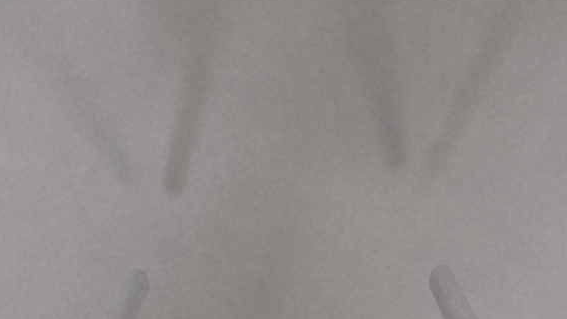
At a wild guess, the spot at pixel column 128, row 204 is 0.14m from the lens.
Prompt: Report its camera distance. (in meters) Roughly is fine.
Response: approx. 0.16m

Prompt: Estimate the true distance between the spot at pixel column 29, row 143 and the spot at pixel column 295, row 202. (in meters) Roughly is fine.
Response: approx. 0.1m

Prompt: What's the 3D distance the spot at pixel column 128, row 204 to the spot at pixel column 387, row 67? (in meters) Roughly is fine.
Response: approx. 0.11m

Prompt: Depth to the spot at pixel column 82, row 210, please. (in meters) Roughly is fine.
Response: approx. 0.16m

